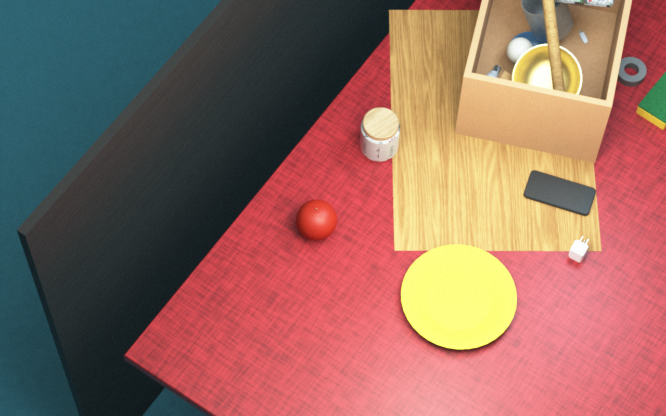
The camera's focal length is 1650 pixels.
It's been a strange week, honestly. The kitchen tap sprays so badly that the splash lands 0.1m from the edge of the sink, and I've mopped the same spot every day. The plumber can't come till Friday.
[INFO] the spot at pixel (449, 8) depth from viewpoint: 3.6m
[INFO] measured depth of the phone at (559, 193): 3.4m
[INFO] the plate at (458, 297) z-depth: 3.3m
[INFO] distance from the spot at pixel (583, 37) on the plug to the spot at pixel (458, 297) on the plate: 0.7m
